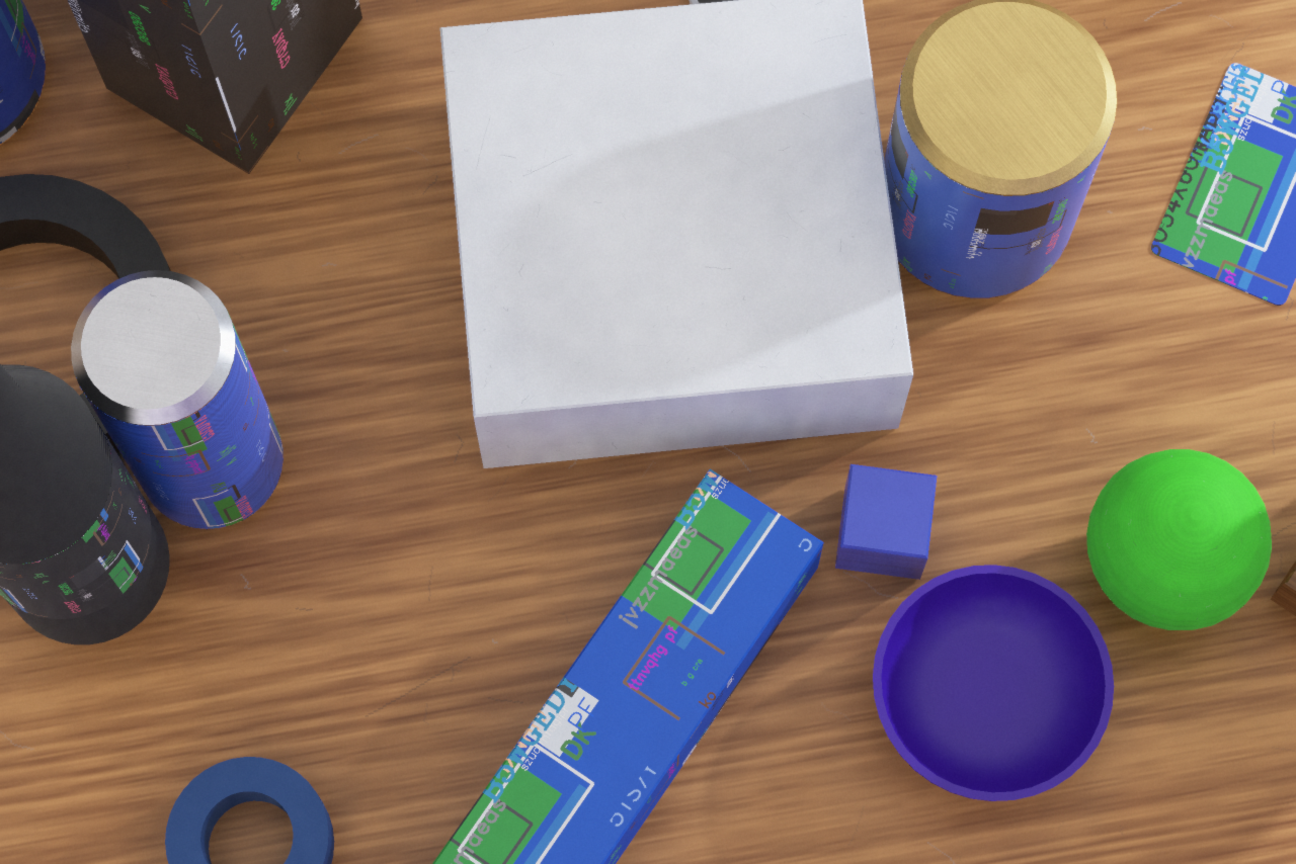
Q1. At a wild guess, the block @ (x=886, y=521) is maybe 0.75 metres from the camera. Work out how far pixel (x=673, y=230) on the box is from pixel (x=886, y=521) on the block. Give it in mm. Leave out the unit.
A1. 127

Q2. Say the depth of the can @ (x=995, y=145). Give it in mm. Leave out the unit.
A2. 953

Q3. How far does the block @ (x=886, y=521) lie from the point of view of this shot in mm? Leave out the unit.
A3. 996

